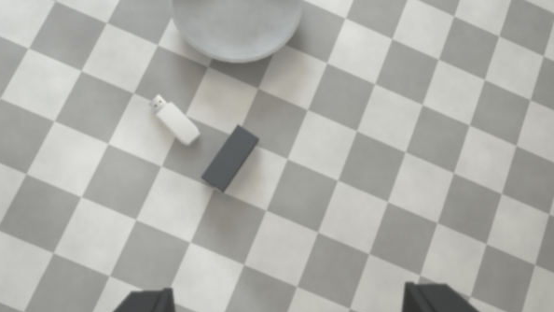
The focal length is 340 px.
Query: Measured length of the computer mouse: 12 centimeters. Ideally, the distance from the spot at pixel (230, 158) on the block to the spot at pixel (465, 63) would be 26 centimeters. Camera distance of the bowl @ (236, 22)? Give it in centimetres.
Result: around 30.7 centimeters
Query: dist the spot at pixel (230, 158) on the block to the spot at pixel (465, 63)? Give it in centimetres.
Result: around 24.1 centimeters
